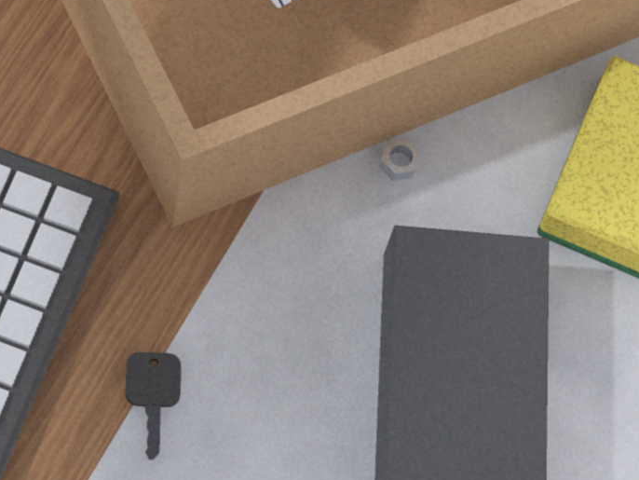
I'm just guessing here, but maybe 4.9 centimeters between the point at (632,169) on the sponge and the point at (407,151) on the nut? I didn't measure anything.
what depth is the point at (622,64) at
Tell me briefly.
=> Approximately 109 centimeters.
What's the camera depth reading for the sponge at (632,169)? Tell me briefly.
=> Somewhere near 107.1 centimeters.
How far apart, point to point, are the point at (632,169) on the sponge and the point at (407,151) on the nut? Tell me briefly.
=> The distance is about 10.1 centimeters.
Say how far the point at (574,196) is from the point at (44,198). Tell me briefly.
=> Looks like 23.3 centimeters.
